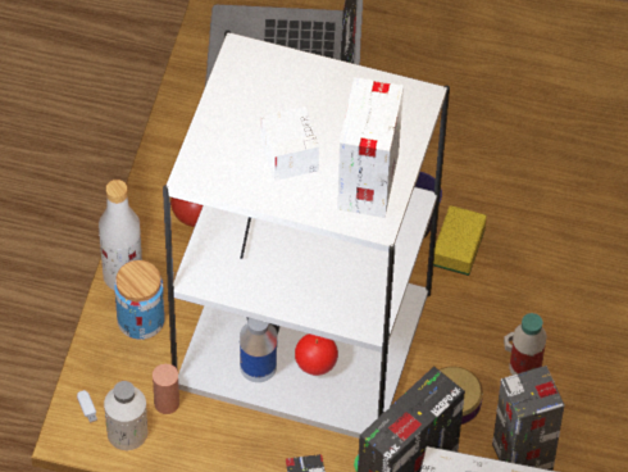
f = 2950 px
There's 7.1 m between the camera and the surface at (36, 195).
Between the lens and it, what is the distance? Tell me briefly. 7.1 m.
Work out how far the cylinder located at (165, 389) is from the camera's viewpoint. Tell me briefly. 5.53 m from the camera.
